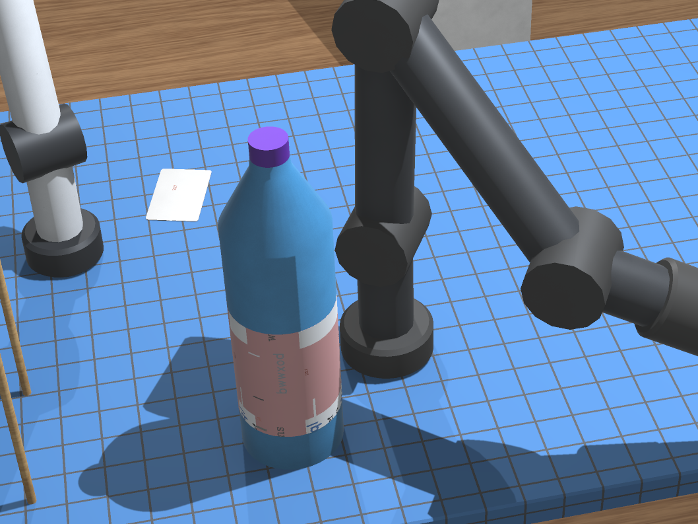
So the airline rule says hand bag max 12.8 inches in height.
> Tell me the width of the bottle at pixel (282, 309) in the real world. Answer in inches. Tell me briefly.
My estimate is 3.4 inches.
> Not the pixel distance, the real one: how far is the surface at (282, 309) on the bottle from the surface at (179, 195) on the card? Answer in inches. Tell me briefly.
It's about 17.4 inches.
